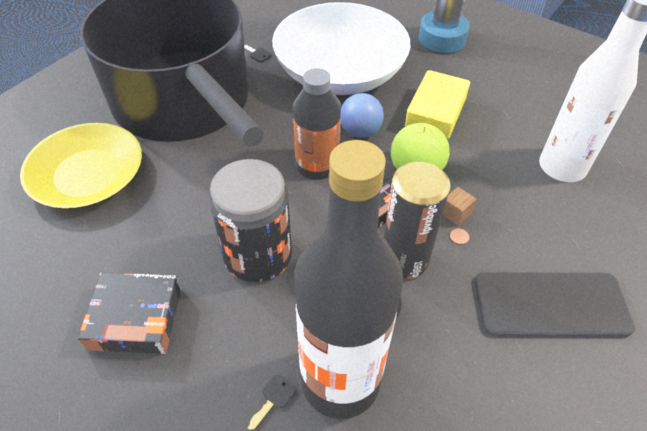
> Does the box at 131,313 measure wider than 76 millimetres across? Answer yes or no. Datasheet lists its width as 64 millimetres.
No.
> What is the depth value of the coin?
489 millimetres.
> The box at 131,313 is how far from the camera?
419 millimetres.
